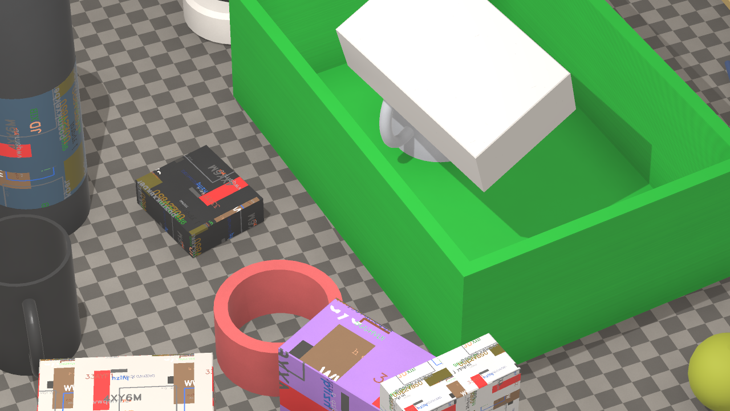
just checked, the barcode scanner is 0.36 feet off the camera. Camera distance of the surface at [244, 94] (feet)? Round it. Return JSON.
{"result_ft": 7}

